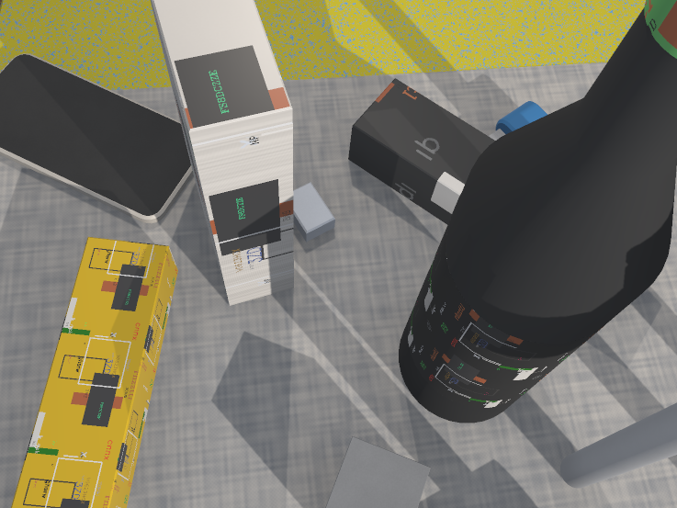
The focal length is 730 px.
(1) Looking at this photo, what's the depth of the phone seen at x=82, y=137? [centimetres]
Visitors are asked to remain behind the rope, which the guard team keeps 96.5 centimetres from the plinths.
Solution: 46.6 centimetres
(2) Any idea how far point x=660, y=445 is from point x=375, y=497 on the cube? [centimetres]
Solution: 13.4 centimetres
